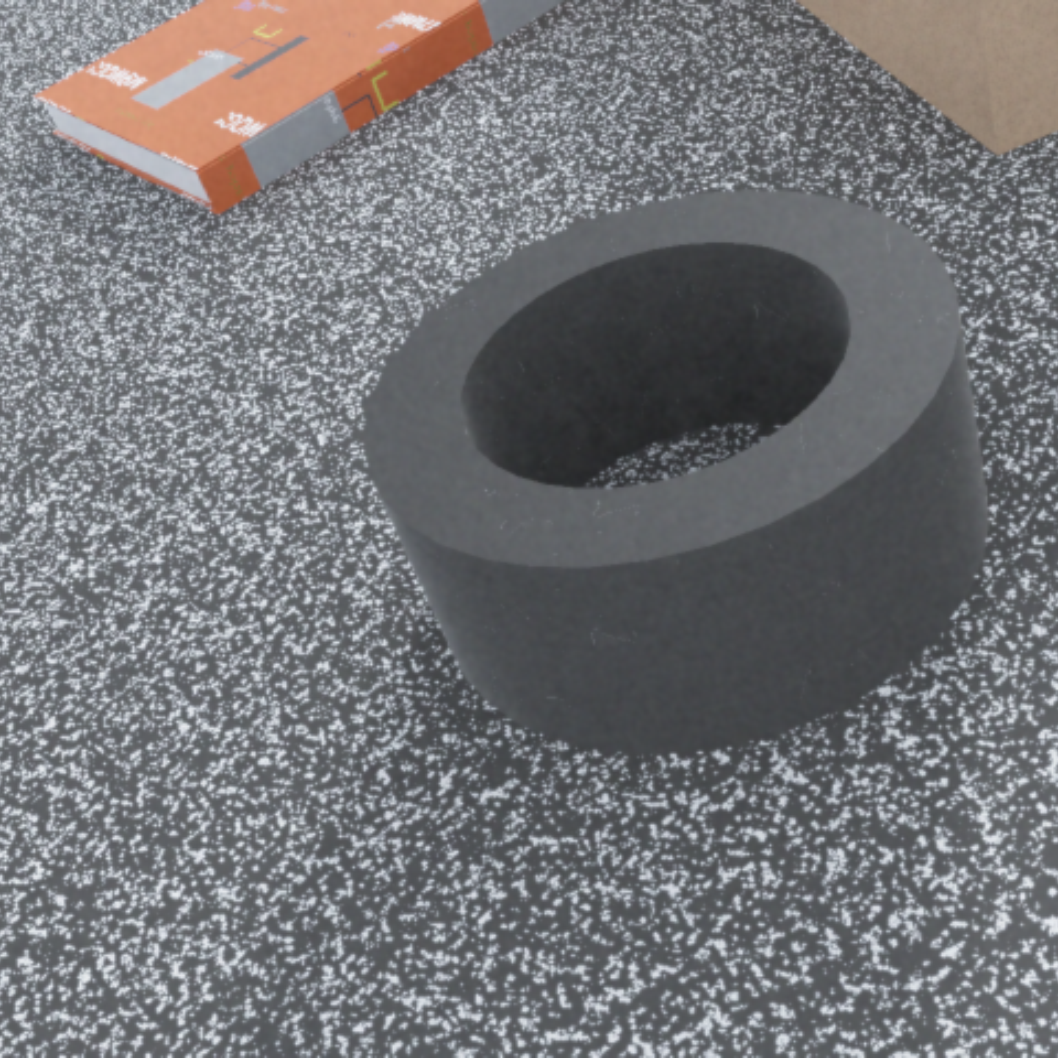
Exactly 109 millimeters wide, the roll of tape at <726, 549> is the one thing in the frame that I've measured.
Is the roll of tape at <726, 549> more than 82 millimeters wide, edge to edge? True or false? true
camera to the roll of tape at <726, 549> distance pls 269 millimeters from the camera.
